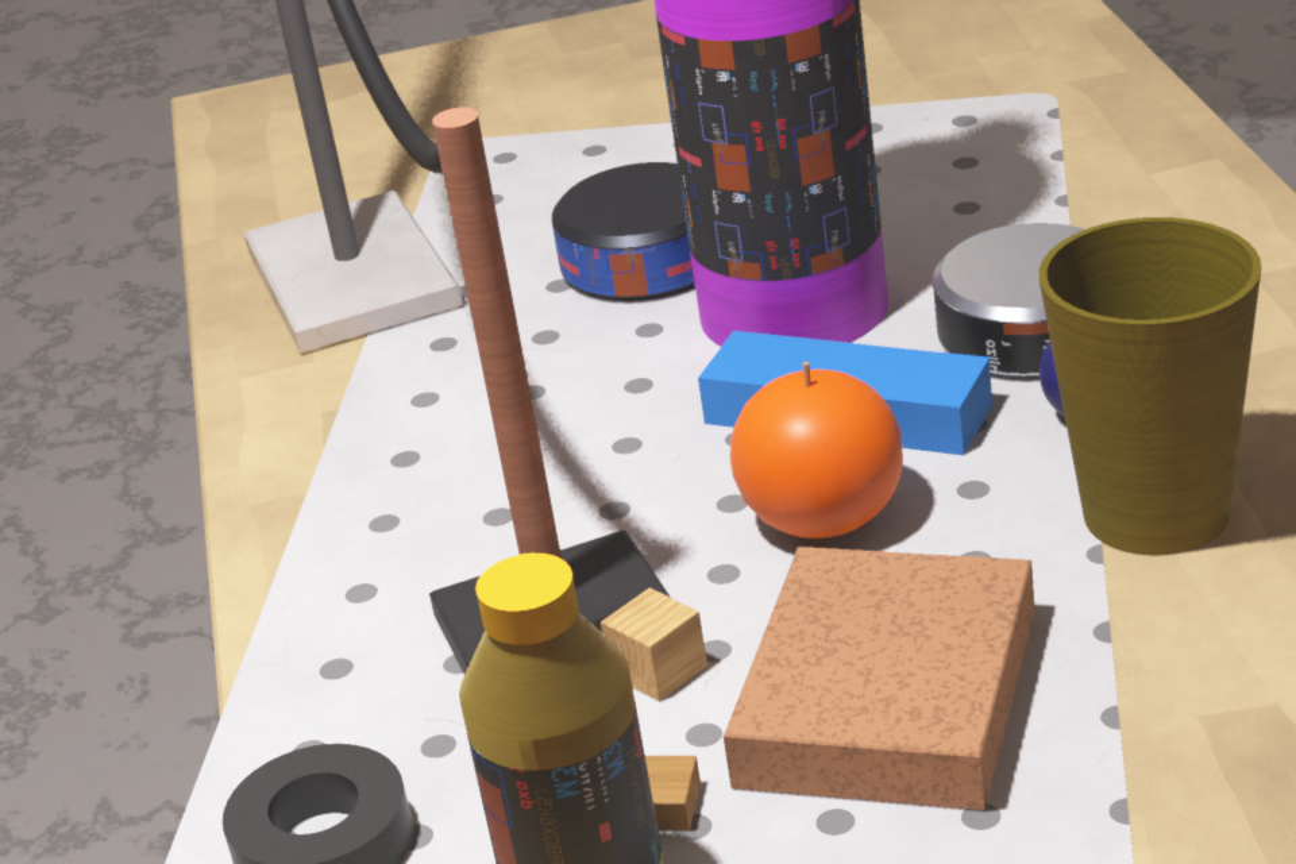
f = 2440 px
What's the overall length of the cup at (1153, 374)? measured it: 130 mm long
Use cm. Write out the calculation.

Physical size = 13.0 cm (from the question)
So the length is 13.0 cm.
